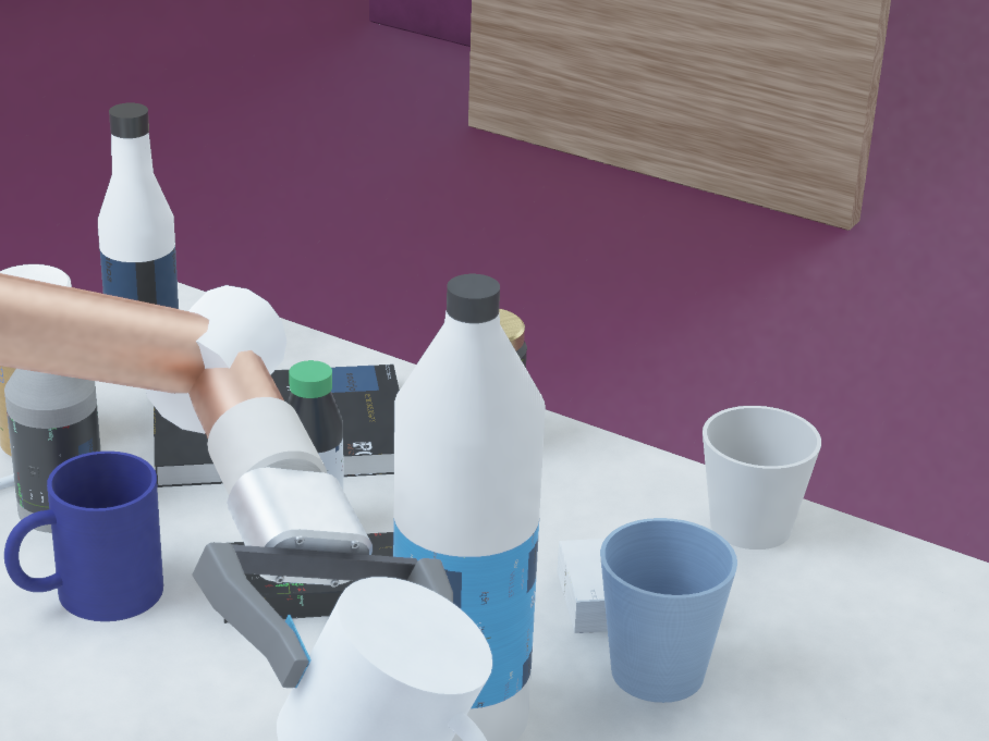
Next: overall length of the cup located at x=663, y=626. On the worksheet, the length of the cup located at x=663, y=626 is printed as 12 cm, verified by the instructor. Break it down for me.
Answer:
True size ~ 12.0 cm, as given
No estimate is needed, so the answer is 12.0 cm.
